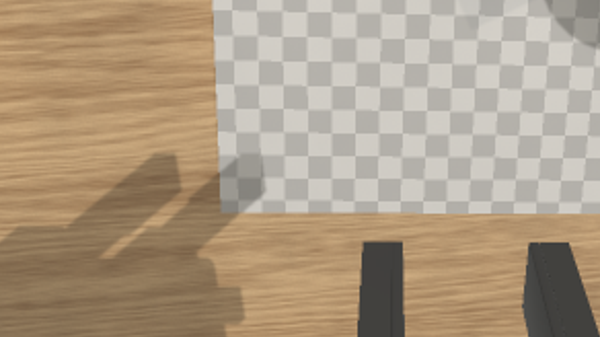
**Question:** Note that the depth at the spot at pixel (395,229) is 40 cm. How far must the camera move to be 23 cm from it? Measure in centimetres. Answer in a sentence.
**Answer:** That comes to 17 cm.

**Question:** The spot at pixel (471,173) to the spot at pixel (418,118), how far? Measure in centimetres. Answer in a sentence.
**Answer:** I get 3.7 cm.

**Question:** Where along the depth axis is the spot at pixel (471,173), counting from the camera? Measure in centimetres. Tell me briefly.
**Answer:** 38.9 cm.

